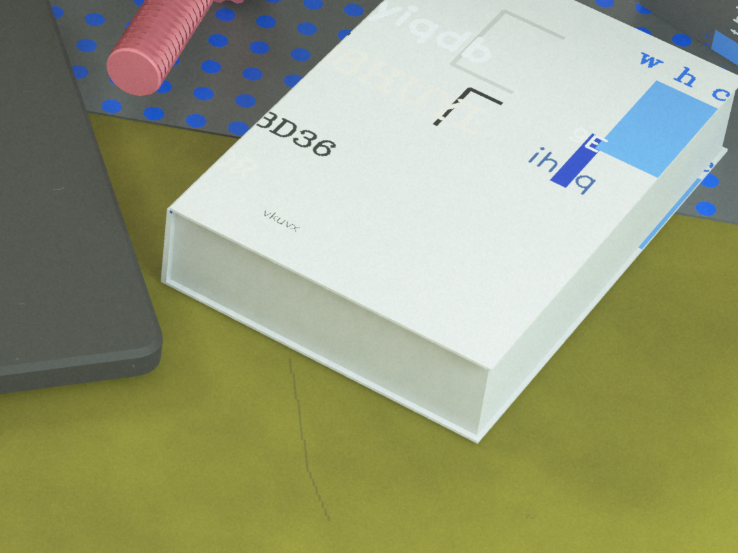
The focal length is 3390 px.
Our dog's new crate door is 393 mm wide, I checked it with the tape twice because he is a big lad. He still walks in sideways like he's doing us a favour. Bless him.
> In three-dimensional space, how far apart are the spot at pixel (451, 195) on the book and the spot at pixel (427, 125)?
As the crow flies, the spot at pixel (451, 195) on the book to the spot at pixel (427, 125) is 33 mm.
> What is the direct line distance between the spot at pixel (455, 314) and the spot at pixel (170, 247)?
Taking depth into account, the spot at pixel (455, 314) and the spot at pixel (170, 247) are 97 mm apart.
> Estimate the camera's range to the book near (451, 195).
The book near (451, 195) sits 1075 mm from the camera.
